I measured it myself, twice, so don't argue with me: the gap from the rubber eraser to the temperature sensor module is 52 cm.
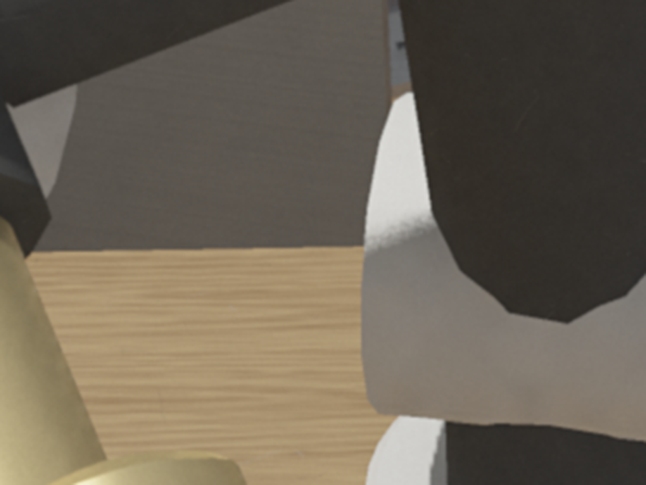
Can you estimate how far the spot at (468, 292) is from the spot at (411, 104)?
6.9 cm
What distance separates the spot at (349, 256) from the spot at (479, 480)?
21.4 cm
